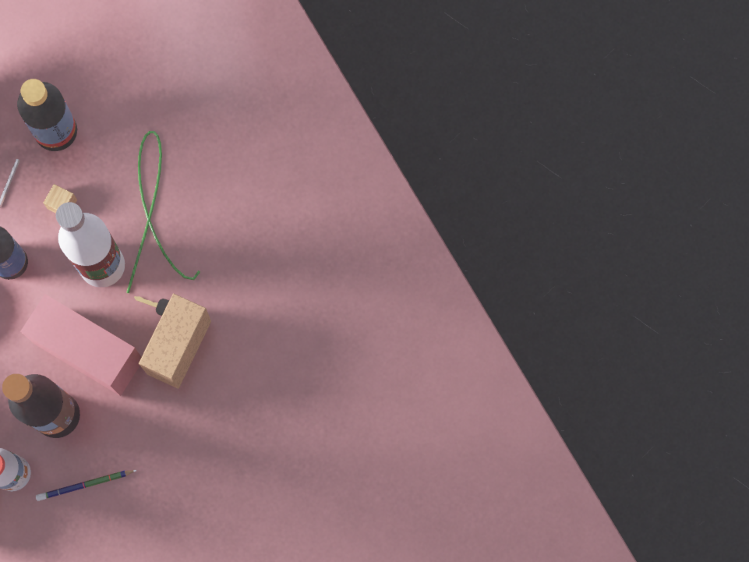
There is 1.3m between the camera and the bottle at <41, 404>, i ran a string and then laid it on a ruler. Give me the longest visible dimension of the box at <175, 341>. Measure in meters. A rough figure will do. Approximately 0.1m.
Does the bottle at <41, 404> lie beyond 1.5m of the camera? Nope.
